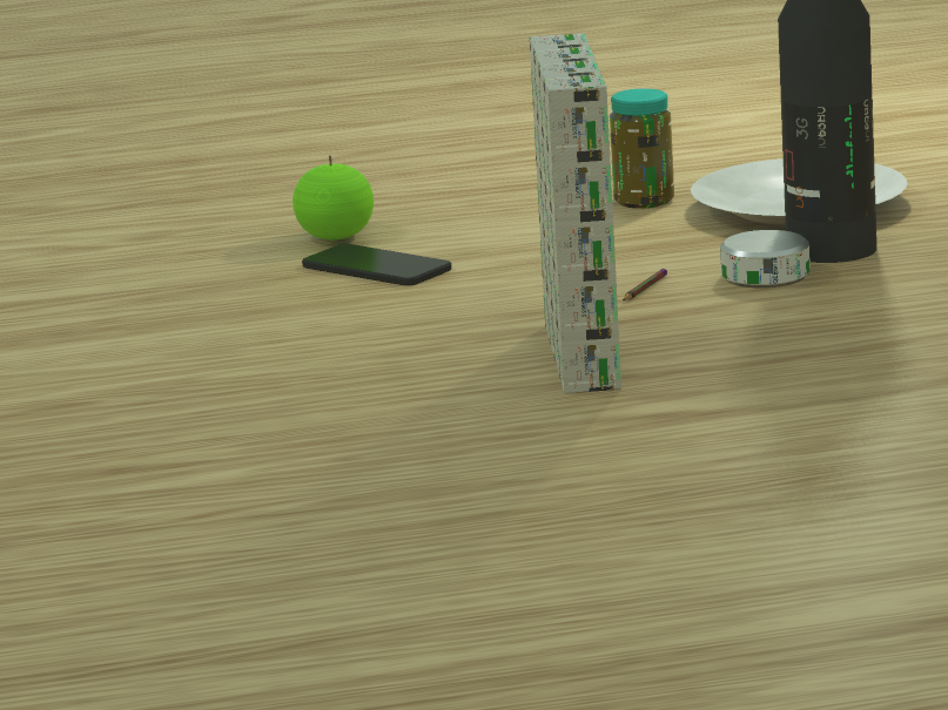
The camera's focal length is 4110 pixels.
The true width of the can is 0.08 m.
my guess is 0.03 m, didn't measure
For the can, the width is 0.08 m.
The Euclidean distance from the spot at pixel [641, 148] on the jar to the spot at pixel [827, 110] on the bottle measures 0.3 m.
